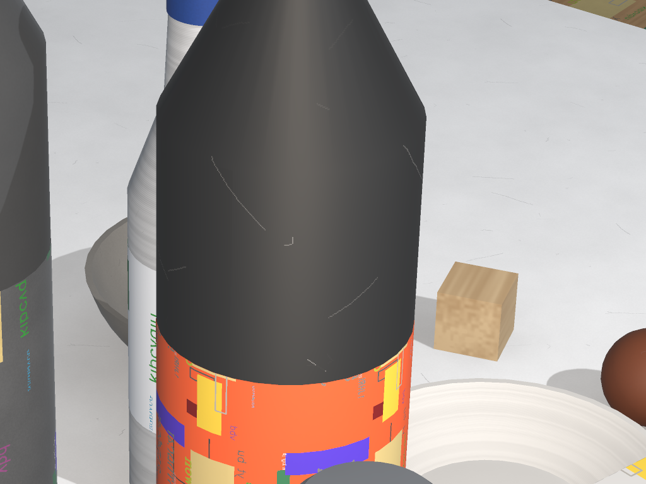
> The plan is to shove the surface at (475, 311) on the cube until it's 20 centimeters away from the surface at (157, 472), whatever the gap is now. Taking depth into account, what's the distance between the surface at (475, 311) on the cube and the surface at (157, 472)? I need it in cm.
Roughly 27.7 centimeters.
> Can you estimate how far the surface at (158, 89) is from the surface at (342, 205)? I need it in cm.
Roughly 58.5 centimeters.
